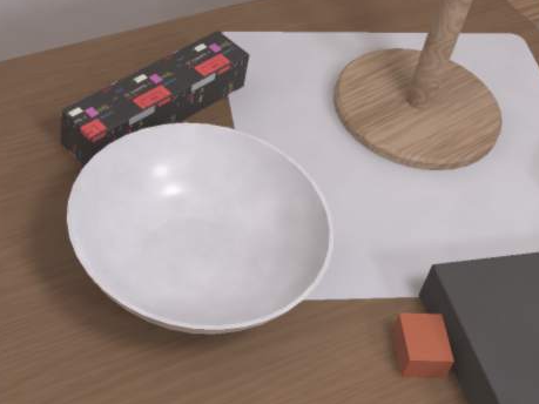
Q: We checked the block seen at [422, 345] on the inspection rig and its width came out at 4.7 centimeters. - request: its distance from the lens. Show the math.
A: Physical size = 4.7 cm (your figure)
Endpoints: (396, 350), (447, 339)
Size in pixels = sqrt((447 - 396)**2 + (350 - 339)**2) = 52 px
Focal length ~ 1000 px
Depth = focal length * physical size / size in pixels = 1000 * 4.7 / 52 = 90.4 cm
